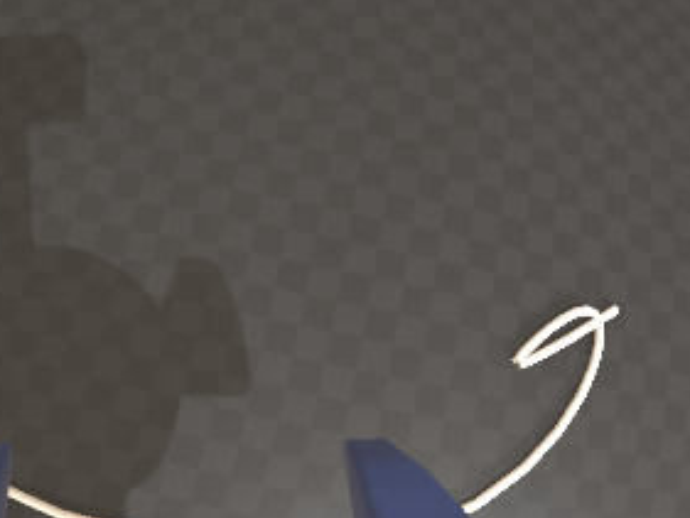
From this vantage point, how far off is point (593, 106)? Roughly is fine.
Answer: 14 inches
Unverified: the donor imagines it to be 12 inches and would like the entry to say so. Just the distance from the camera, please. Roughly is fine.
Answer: 14 inches
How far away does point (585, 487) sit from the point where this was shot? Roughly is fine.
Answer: 12 inches
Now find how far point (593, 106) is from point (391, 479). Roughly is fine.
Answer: 12 inches
